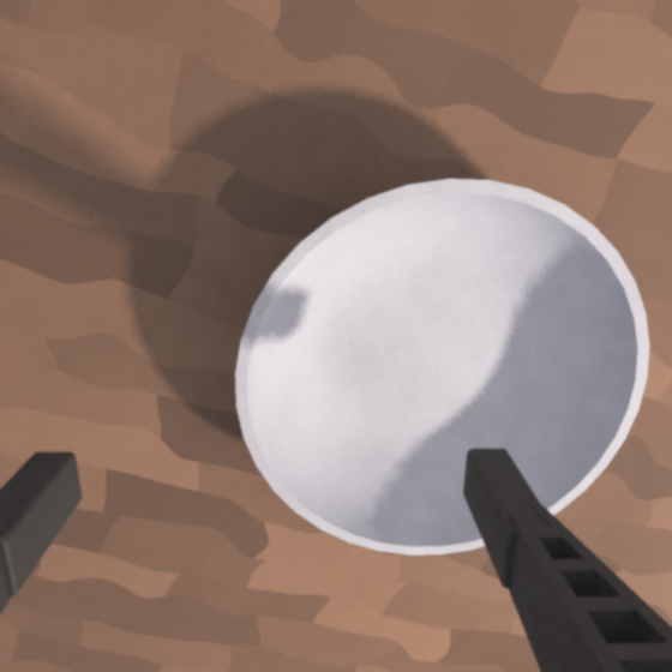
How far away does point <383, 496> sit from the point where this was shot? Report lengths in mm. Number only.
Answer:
171
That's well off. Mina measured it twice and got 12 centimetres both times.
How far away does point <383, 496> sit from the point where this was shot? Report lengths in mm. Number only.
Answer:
120
